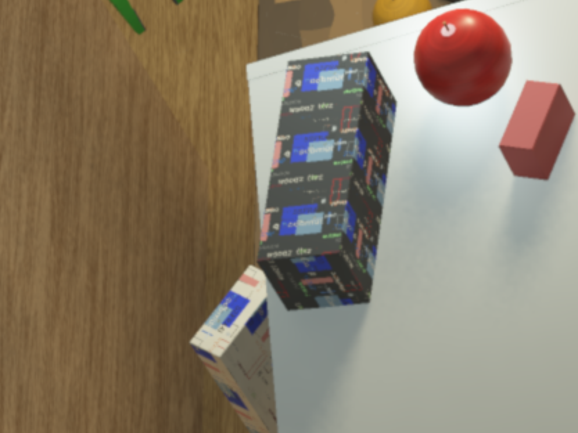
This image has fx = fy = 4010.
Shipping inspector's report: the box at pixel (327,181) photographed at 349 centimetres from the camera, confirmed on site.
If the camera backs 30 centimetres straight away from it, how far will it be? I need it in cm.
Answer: 379 centimetres
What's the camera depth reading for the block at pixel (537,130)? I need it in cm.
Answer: 348 centimetres
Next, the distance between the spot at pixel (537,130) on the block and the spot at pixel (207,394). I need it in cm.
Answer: 160 centimetres
